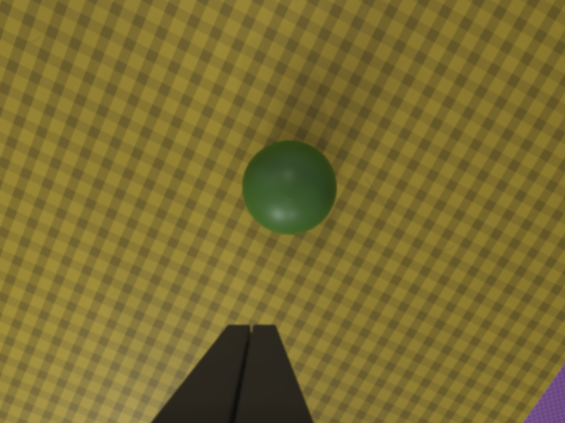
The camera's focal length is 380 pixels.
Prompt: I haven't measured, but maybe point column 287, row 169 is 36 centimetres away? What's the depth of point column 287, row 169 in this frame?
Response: ~23 centimetres

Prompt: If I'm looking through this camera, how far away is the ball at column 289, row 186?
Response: ~23 centimetres

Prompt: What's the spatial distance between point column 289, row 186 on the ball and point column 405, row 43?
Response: ~15 centimetres

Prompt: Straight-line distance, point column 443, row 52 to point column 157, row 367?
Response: ~35 centimetres

